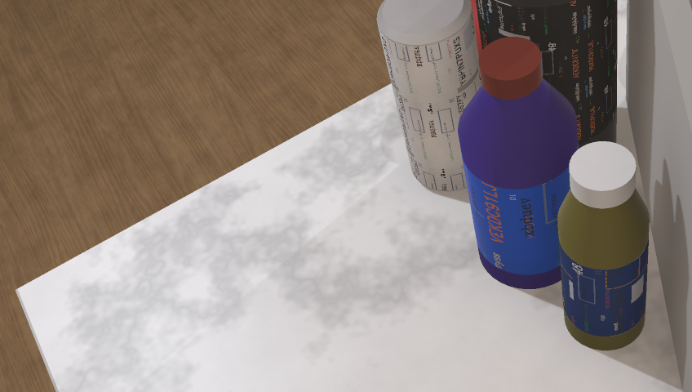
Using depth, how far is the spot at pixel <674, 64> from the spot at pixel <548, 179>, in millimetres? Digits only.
94
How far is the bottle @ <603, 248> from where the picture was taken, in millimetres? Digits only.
482
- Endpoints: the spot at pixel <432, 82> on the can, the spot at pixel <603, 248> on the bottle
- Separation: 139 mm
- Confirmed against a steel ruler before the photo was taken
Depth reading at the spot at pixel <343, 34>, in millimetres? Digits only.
1892
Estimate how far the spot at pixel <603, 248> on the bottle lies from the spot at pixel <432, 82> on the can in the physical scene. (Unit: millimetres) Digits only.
139
